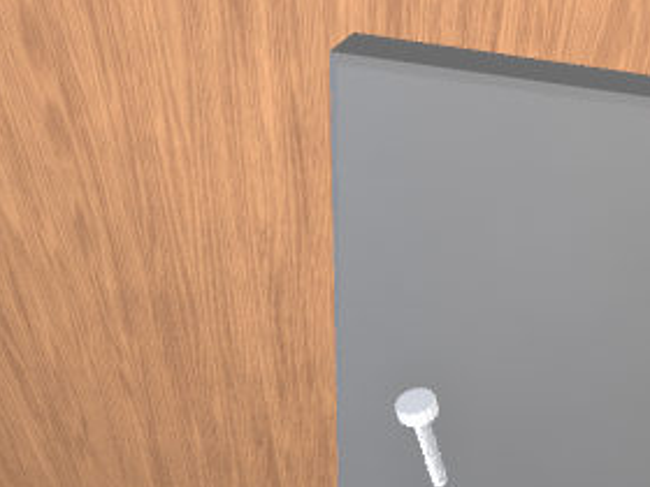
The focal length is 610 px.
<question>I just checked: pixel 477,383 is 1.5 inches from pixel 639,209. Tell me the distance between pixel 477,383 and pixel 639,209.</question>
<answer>According to the information above, 1.5 inches.</answer>
